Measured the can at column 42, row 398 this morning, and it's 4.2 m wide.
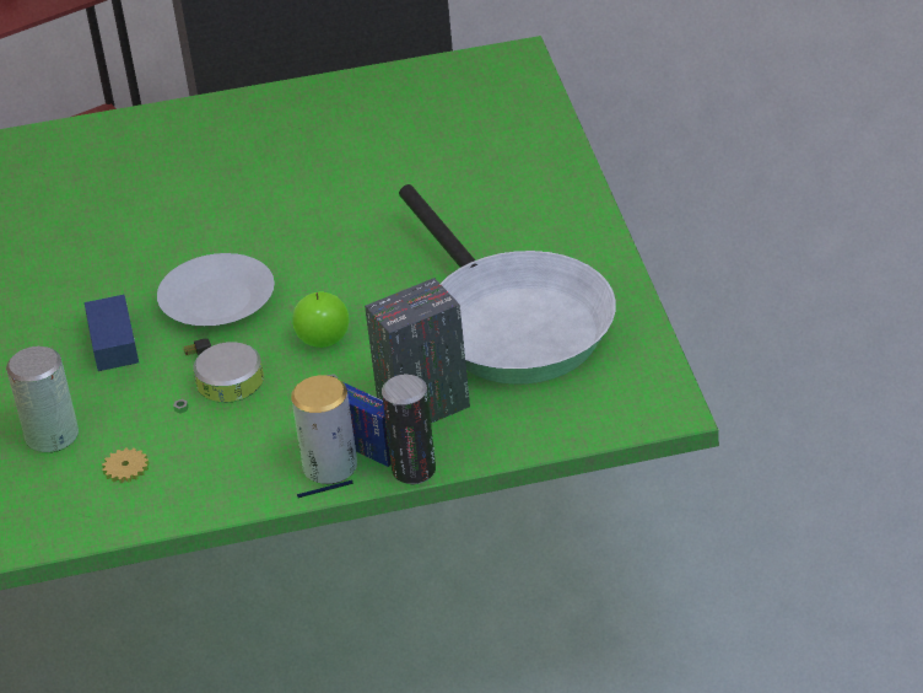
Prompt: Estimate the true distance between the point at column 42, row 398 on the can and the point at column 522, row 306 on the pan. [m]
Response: 0.63 m

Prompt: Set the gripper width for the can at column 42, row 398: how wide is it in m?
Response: Roughly 0.06 m. The 4.2 m figure must have the wrong number or unit.

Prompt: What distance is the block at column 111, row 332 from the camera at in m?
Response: 2.96 m

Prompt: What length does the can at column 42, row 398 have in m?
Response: 0.13 m

